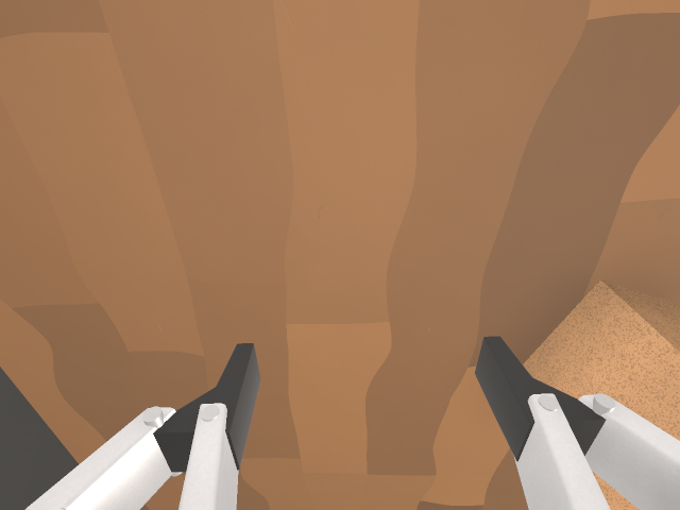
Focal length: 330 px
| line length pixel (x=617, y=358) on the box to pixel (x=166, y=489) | 0.35 meters |
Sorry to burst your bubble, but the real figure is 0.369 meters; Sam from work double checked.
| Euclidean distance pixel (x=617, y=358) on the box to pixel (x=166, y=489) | 0.369 meters |
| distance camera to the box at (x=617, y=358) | 0.156 meters |
